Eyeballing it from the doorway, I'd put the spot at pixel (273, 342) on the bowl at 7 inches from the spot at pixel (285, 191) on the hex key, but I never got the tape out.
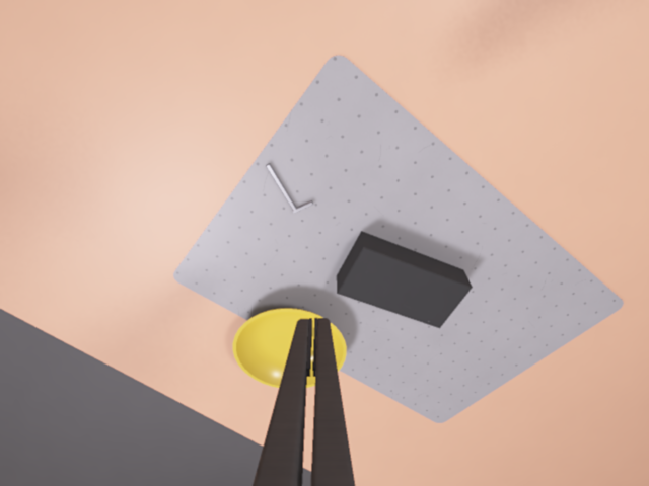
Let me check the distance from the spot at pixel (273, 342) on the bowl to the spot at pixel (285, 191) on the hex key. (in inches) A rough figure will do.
About 6 inches.
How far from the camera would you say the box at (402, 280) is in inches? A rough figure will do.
About 12 inches.
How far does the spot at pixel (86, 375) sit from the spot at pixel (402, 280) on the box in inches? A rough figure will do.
About 54 inches.
